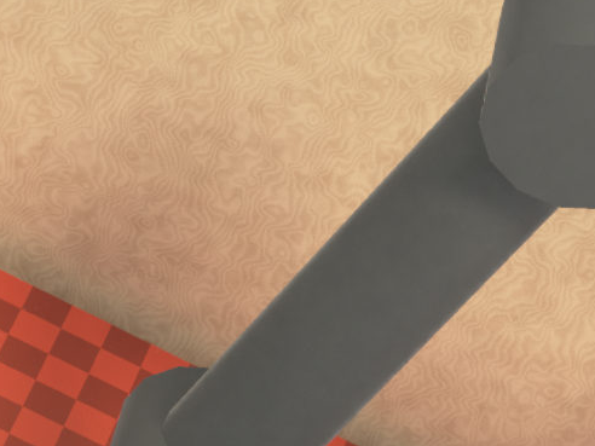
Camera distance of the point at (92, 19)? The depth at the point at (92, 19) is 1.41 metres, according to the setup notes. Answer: 1.41 metres
